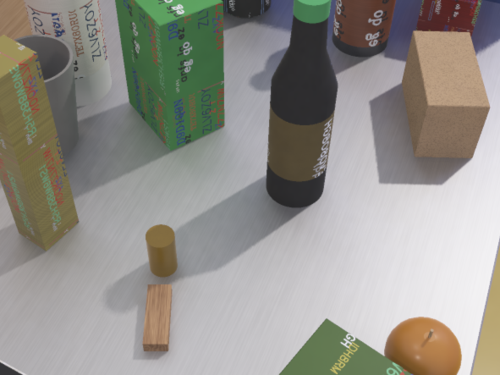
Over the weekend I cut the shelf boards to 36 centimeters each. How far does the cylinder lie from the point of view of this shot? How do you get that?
Physical span ≈ 2.5 cm
Endpoints: (147, 252), (175, 249)
Span in pixels = √((175 - 147)² + (252 - 249)²) = 28 px
Focal length ≈ 750 px
Depth = focal length × physical span / span in pixels = 750 × 2.5 / 28 = 67.0 cm
